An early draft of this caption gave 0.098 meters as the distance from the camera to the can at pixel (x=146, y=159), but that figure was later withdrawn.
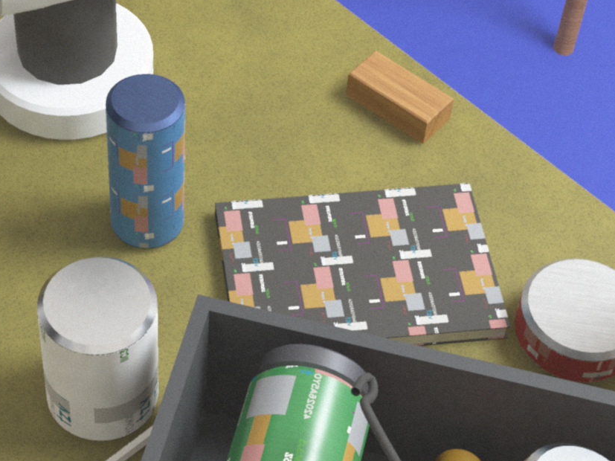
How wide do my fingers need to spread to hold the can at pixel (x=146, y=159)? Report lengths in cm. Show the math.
Distance from the camera ~ 106.9 cm
Endpoints: (108, 160), (184, 160)
Size in the image = 184 - 108 = 76 px
Focal length ~ 1570 px
True size = distance from the camera * size in the image / focal length = 106.9 * 76 / 1570 = 5.2 cm
